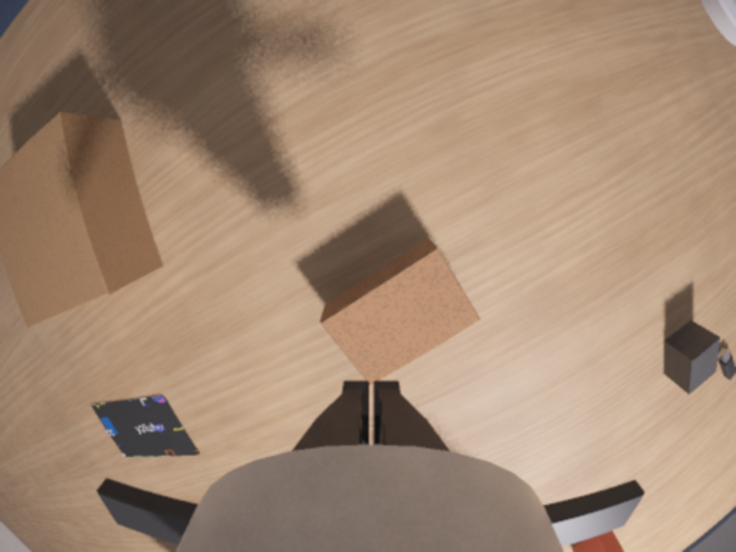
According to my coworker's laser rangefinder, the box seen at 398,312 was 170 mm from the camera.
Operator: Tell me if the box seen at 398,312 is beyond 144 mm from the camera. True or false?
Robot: true
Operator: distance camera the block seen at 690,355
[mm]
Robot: 176 mm
